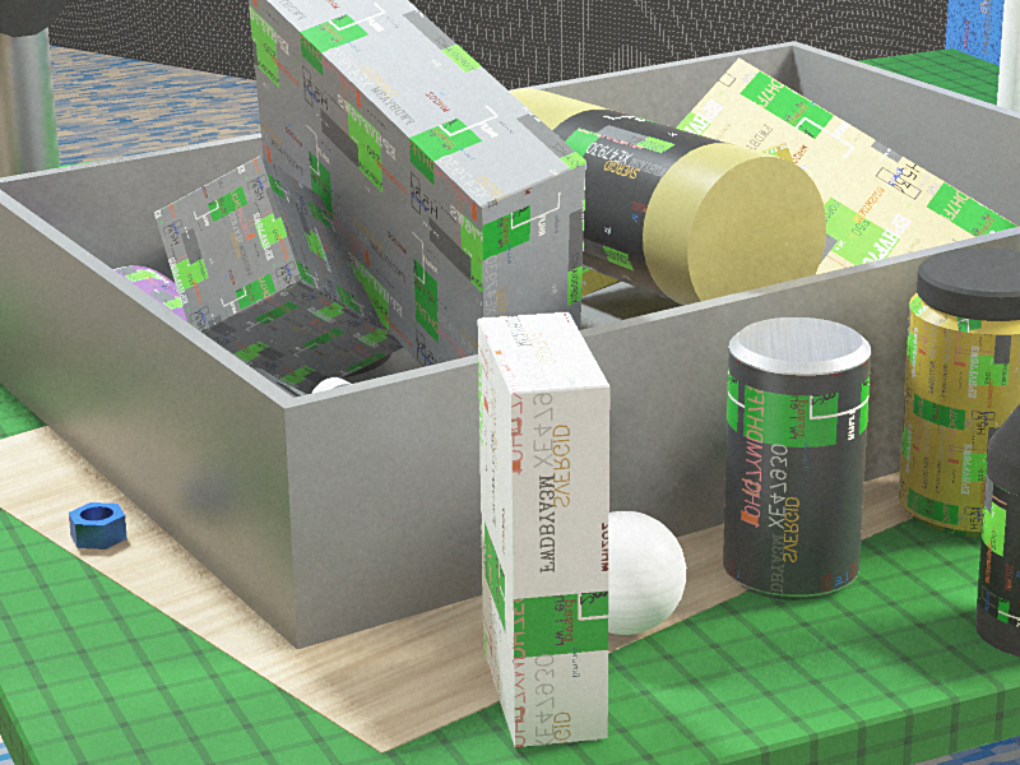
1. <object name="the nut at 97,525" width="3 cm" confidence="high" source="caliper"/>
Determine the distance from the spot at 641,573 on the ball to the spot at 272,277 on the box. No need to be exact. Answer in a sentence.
In the real scene, the spot at 641,573 on the ball and the spot at 272,277 on the box are separated by 29 cm, point to point.
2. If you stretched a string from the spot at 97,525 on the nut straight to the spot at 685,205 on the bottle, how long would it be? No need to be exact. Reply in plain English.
Straight-line distance, the spot at 97,525 on the nut to the spot at 685,205 on the bottle: 37 cm.
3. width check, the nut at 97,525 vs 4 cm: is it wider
No
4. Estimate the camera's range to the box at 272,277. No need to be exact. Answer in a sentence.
The z-distance from the camera to the box at 272,277 is 128 cm.
